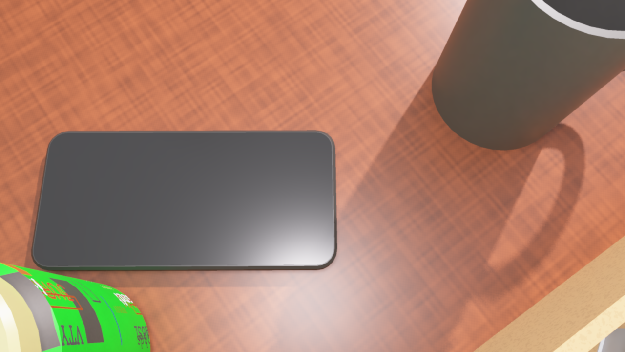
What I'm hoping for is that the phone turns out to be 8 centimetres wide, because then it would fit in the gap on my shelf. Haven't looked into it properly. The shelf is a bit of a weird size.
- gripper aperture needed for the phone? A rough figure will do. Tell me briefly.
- 7 centimetres
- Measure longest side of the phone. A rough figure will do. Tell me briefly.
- It comes to about 15 centimetres.
